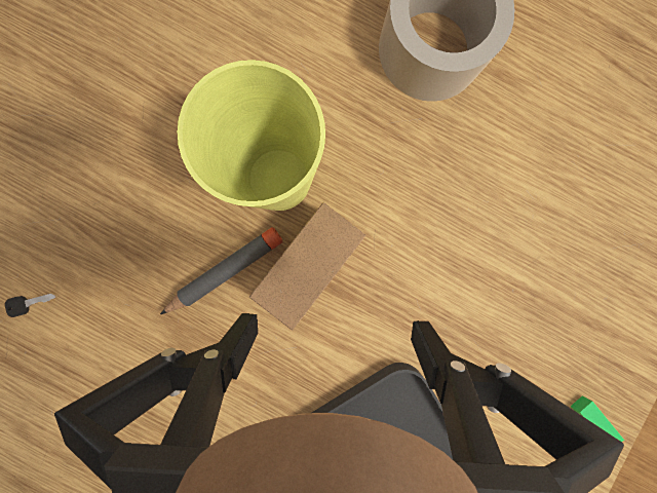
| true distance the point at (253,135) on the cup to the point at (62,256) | 0.225 meters. |
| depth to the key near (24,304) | 0.271 meters. |
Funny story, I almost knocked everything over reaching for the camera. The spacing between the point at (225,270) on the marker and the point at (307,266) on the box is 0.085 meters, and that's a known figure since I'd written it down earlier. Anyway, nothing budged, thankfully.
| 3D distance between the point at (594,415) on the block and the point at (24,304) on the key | 0.566 meters. |
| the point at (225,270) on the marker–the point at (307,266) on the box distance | 0.085 meters. |
